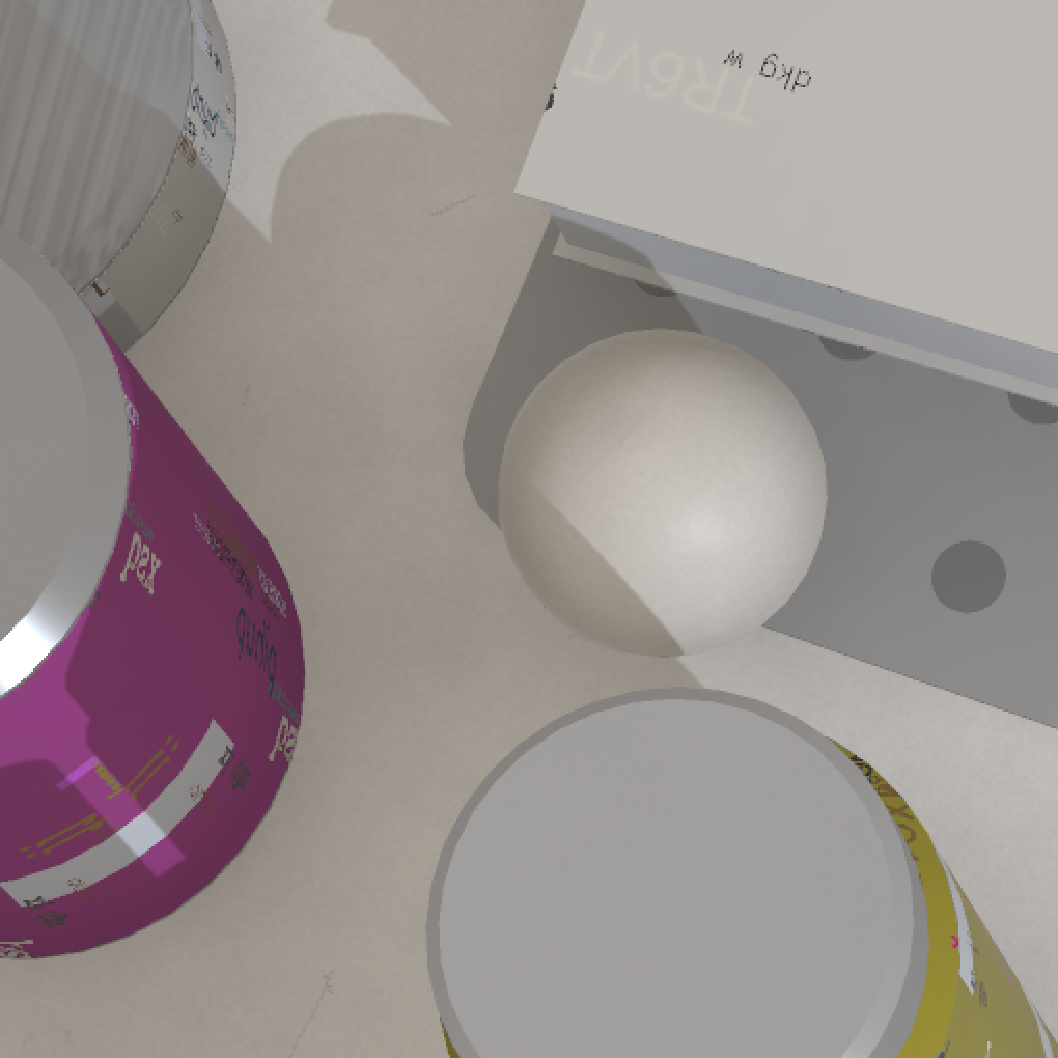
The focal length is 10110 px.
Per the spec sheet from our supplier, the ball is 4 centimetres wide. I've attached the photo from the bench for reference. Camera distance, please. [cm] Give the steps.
Actual size: about 4.0 cm, as given
Opposite edges: (500, 466), (822, 519)
Size in the image = sqrt((822 - 500)^2 + (519 - 466)^2) = 326 px
Distance = focal length * actual size / size in the image = 10110 * 4.0 / 326 = 124.0 cm
